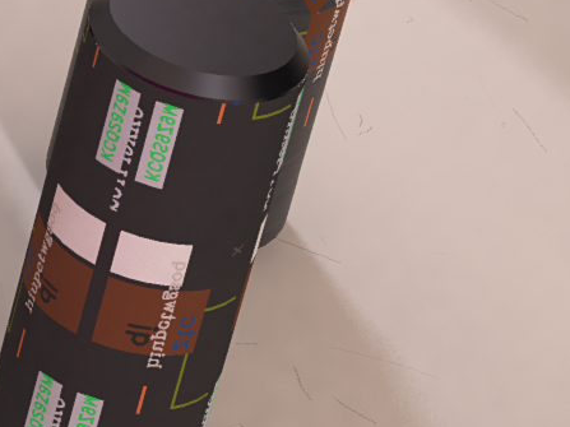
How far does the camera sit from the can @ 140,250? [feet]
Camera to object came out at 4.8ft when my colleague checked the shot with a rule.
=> 4.8ft
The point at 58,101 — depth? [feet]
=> about 5.6ft
